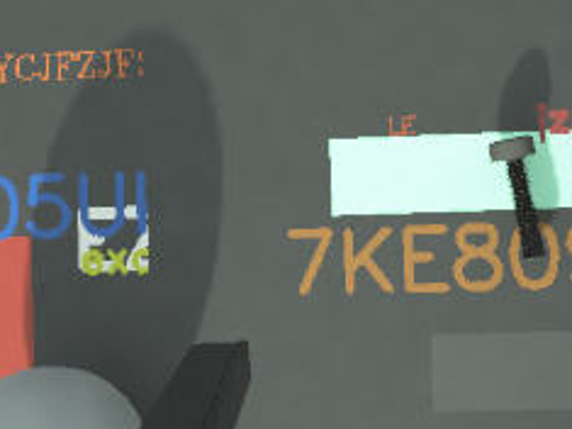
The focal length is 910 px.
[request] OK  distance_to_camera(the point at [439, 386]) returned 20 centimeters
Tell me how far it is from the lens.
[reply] 20 centimeters
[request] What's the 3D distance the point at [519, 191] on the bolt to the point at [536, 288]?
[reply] about 2.3 centimeters
